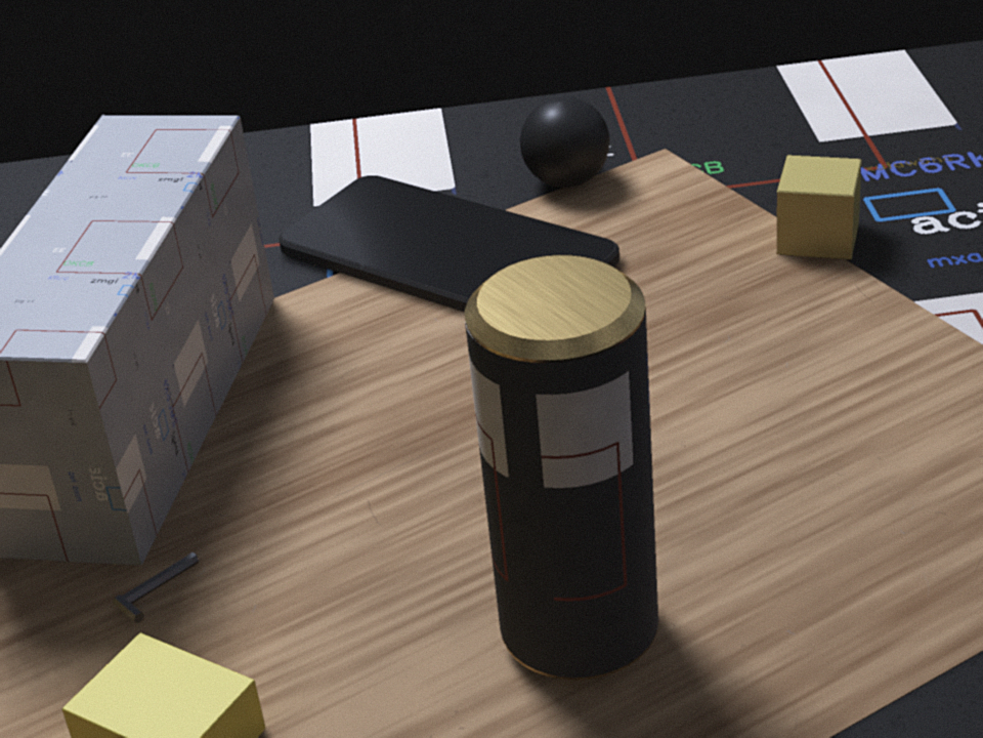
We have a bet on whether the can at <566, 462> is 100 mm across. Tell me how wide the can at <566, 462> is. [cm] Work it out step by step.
Distance from the camera ~ 52.1 cm
Edges: (483, 472), (651, 462)
Size in the image = sqrt((651 - 483)**2 + (472 - 462)**2) = 168 px
Focal length ~ 1720 px
Actual size = distance from the camera * size in the image / focal length = 52.1 * 168 / 1720 = 5.1 cm
